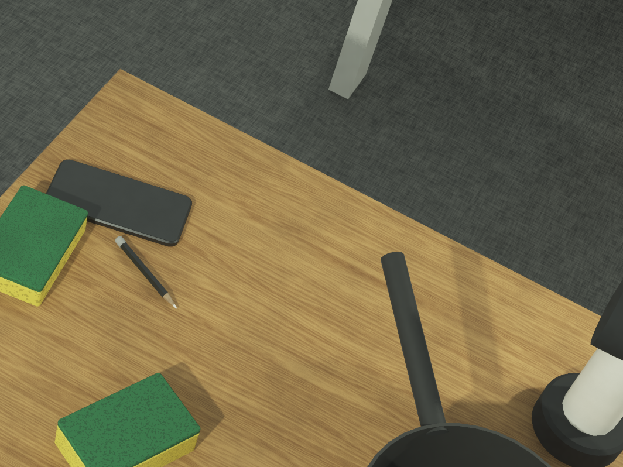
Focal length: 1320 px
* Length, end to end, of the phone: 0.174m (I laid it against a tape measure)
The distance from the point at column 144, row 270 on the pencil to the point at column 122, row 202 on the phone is 0.107m.
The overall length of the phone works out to 0.174m.
